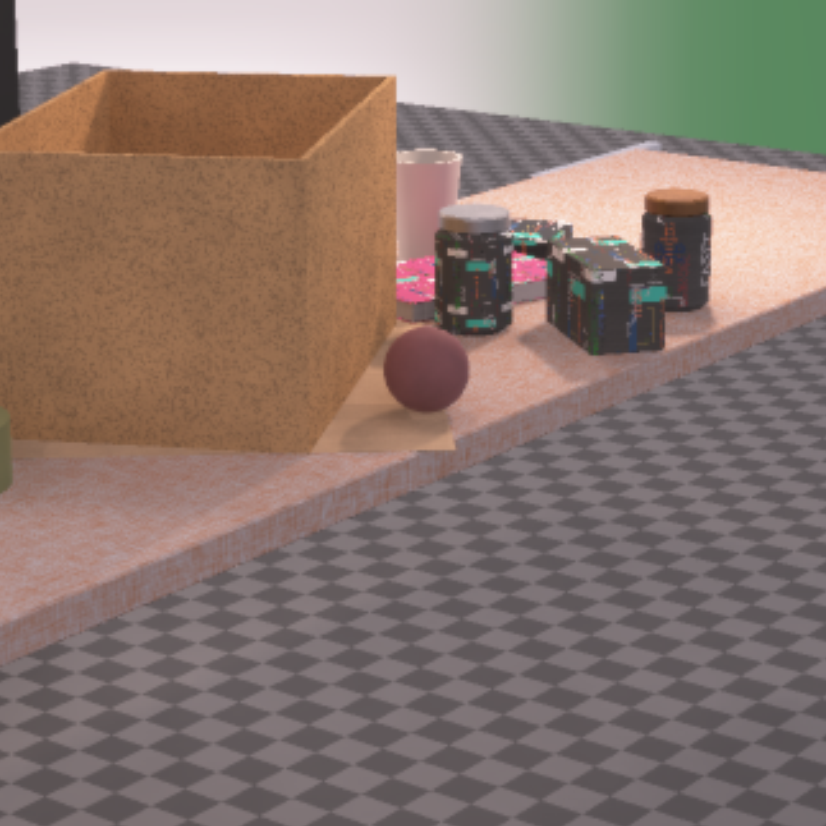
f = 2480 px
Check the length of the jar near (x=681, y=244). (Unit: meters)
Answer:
about 0.11 m
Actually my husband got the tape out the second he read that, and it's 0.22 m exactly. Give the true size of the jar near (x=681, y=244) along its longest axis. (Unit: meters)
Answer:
0.22 m
